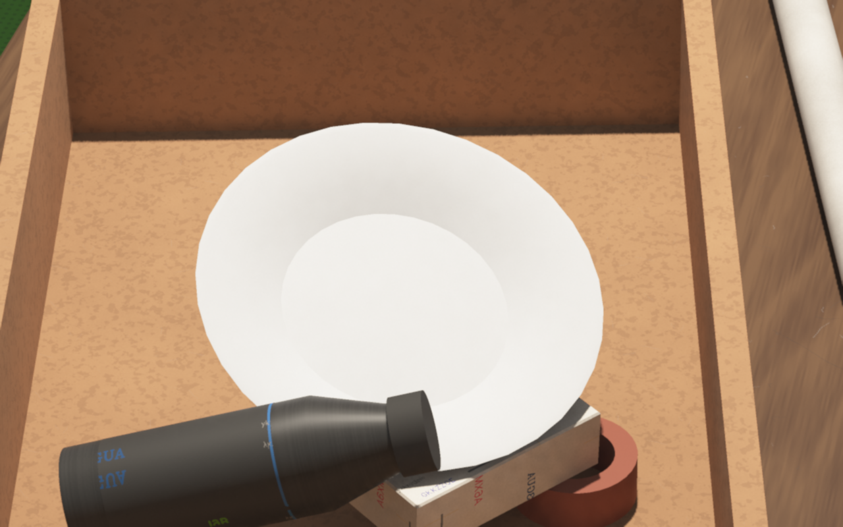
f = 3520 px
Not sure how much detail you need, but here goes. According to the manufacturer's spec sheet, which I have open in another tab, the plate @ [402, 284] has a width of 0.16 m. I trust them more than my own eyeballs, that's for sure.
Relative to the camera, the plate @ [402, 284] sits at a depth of 1.38 m.
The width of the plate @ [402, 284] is 0.16 m.
